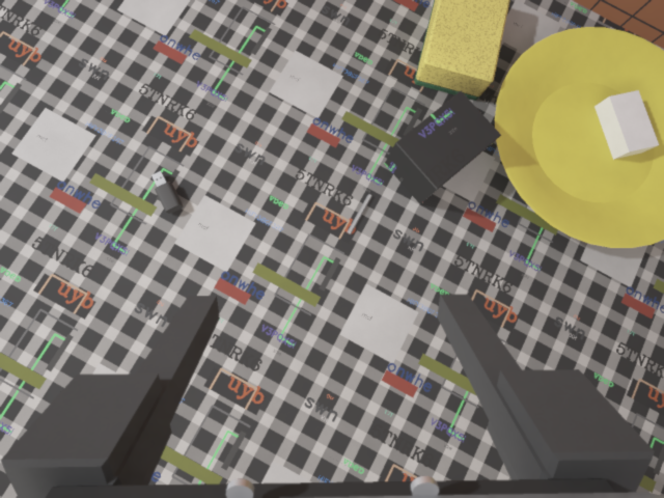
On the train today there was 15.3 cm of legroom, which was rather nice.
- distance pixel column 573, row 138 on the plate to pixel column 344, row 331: 27.5 cm.
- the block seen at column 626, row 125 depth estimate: 32.6 cm.
